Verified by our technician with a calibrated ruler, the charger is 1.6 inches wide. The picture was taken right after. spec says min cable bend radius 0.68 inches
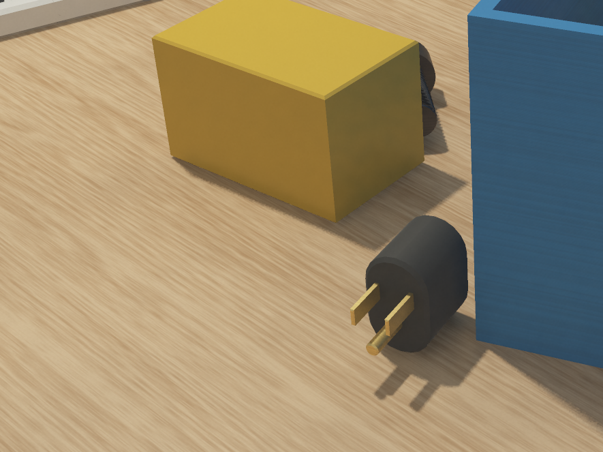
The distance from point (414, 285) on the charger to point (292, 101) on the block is 3.9 inches.
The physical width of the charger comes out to 1.6 inches.
